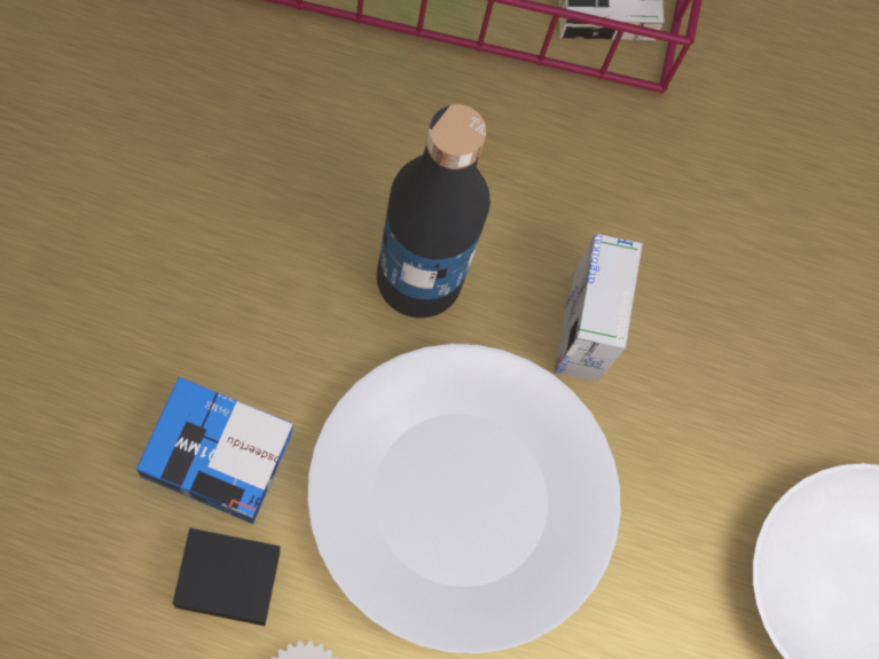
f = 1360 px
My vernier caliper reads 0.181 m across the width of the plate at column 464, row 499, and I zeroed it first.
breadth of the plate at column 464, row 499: 0.181 m
